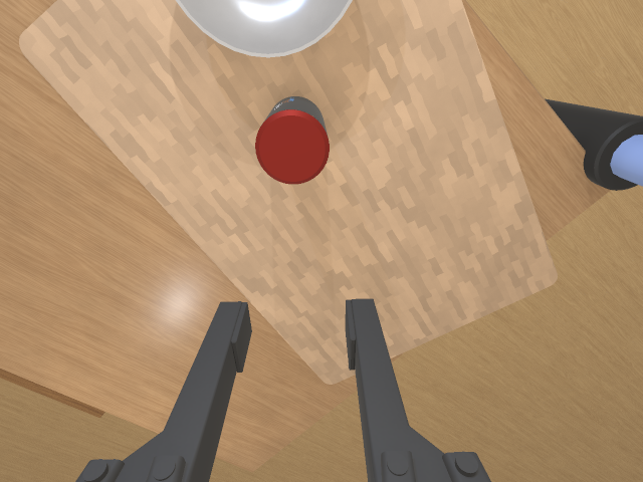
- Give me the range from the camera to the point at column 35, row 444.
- ~209.7 cm.
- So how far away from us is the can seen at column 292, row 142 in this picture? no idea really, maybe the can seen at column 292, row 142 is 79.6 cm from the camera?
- ~30.2 cm.
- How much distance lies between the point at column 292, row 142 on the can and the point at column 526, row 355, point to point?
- ~208.4 cm.
